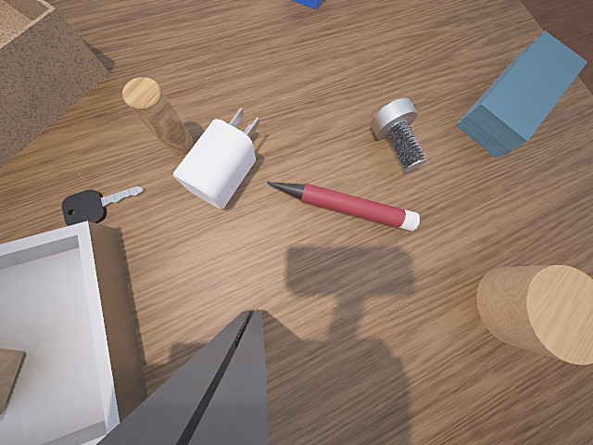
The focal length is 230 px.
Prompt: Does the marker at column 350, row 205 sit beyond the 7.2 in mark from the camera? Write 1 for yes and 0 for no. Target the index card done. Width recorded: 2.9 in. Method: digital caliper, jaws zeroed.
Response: 0.

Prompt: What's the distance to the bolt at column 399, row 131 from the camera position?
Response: 6.5 in.

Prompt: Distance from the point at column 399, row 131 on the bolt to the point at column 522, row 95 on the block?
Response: 4 in.

